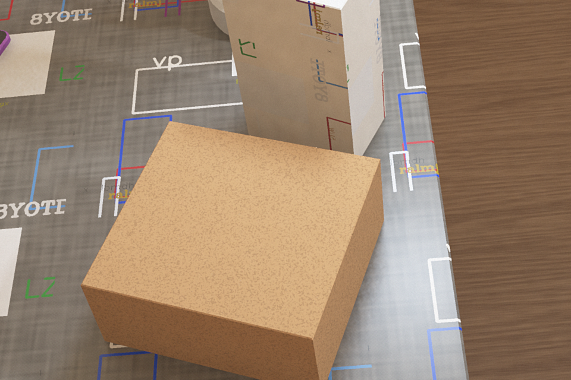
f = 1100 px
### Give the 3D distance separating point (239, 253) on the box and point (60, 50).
36.6 centimetres

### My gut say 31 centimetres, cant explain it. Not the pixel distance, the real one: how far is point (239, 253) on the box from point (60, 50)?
36.6 centimetres

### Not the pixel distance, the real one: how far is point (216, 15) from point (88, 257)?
27.2 centimetres

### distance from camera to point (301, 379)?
75.8 centimetres

